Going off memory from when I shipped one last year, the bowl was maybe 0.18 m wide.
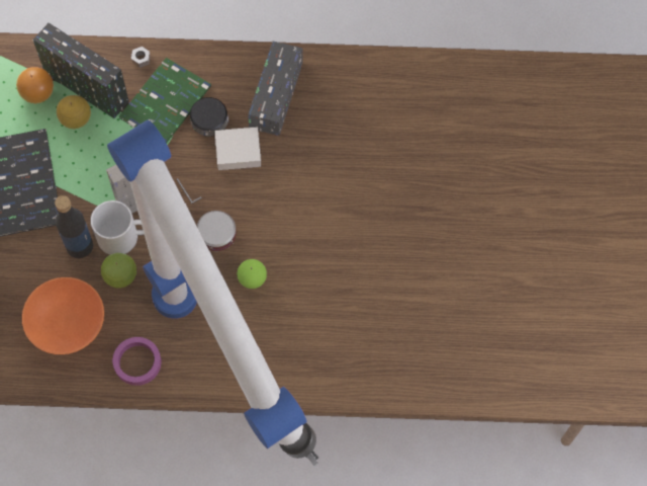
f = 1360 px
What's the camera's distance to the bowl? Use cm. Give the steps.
Physical span: about 16.9 cm
Edges: (22, 315), (103, 315)
Apparent span = 103 - 22 = 81 px
Distance = focal length * physical span / apparent span = 1360 * 16.9 / 81 = 283.8 cm
